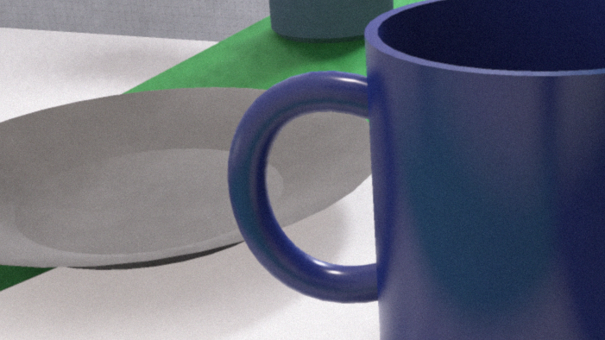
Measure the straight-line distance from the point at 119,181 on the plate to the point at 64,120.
About 54 mm.
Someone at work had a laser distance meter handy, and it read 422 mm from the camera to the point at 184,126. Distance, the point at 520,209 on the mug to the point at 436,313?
It comes to 35 mm.
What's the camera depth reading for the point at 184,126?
Using the given value, 422 mm.
